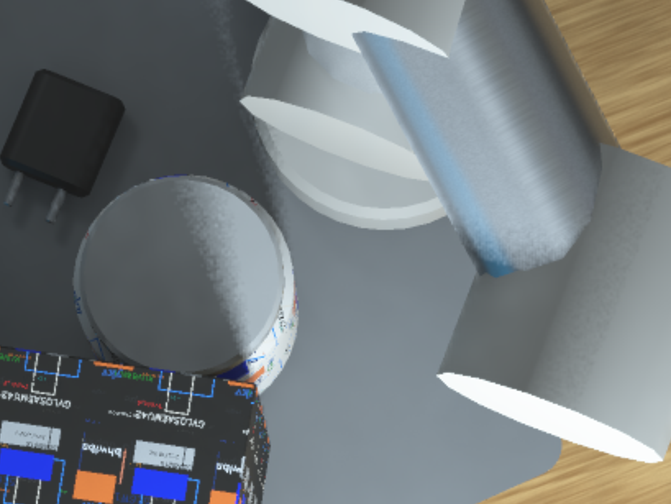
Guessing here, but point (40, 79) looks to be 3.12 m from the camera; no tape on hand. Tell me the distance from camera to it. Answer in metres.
2.26 m, roughly.
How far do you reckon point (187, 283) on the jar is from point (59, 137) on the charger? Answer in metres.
I'd say 0.13 m.
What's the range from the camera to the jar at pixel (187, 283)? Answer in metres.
Around 2.16 m.
